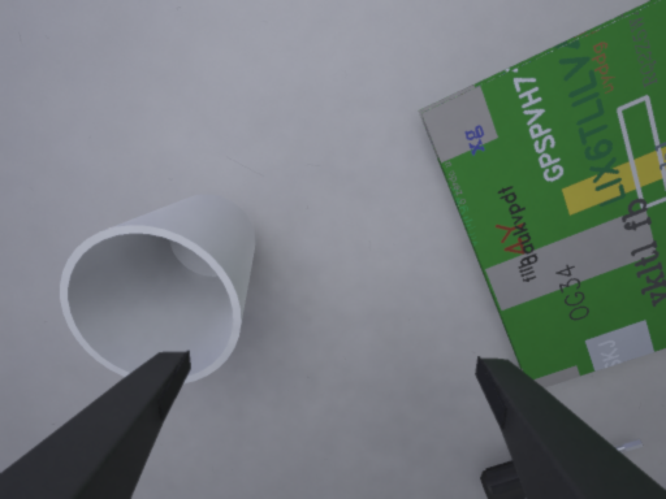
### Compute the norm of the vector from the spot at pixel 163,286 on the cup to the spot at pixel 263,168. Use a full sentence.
A string stretched from the spot at pixel 163,286 on the cup to the spot at pixel 263,168 would measure 7.8 cm.

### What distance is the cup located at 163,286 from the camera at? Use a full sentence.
Measured from the camera, the cup located at 163,286 is 23.2 cm away.

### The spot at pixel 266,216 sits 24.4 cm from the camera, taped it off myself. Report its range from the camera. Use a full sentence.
The distance from the camera to the spot at pixel 266,216 is 24.4 cm.

